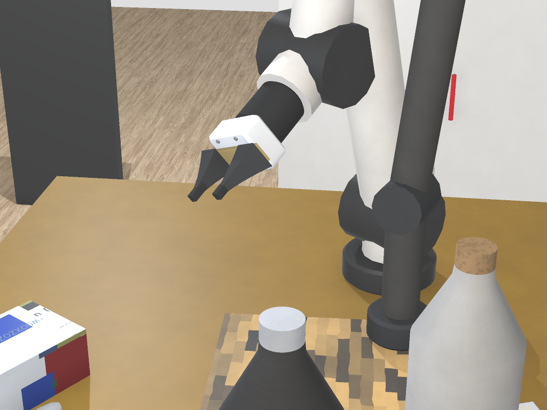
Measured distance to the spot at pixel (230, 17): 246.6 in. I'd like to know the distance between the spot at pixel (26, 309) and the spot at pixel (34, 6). 87.5 in
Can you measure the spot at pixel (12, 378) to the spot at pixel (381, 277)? 22.7 in
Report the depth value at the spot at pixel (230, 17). 246.6 in
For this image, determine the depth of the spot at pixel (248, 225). 68.9 in
